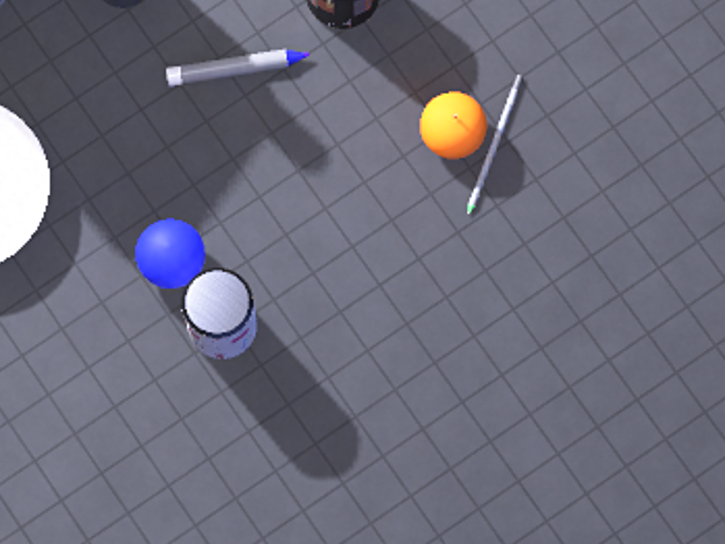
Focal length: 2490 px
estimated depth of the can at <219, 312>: 2.28m
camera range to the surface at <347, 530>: 2.36m
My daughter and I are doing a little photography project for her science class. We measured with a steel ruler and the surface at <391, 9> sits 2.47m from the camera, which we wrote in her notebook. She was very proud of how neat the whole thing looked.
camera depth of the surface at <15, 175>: 2.42m
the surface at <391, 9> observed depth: 2.47m
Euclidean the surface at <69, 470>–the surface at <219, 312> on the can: 0.23m
